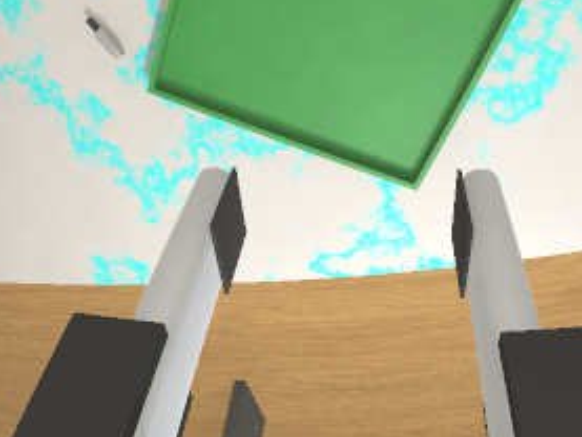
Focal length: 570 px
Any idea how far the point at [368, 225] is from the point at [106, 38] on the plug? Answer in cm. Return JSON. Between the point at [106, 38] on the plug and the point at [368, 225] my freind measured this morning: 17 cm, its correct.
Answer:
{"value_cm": 17}
